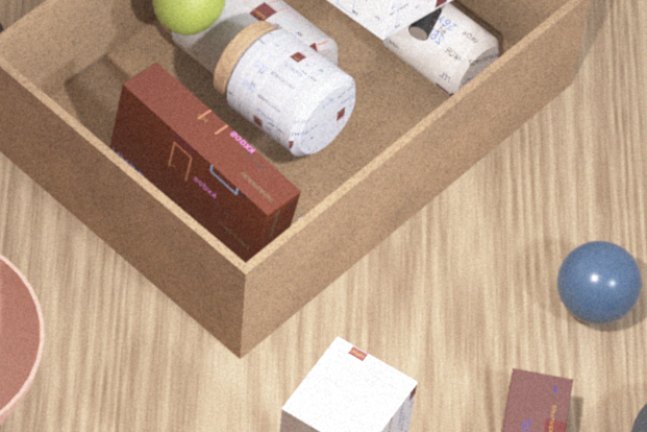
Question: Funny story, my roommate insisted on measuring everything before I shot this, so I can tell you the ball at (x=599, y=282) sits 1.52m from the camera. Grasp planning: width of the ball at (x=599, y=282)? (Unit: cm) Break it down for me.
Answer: Distance ≈ 152.0 cm (given)
Edge pixels: (569, 252), (628, 311)
Apparent size = √((628 - 569)² + (311 - 252)²) = 83 px
Focal length ≈ 2680 px
Physical size = distance × apparent size / focal length = 152.0 × 83 / 2680 = 4.7 cm
